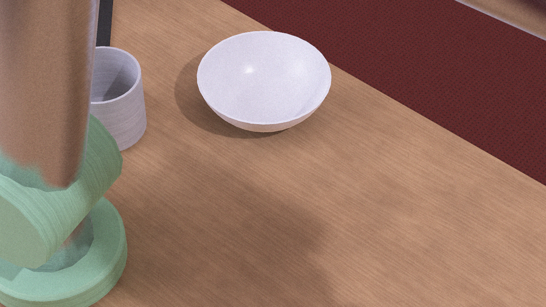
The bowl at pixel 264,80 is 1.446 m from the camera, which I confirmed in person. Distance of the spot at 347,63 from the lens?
2.799 m.
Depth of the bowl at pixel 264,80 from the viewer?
1.446 m.
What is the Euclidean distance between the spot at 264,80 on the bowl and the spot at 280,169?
0.163 m.
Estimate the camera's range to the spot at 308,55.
1.423 m.
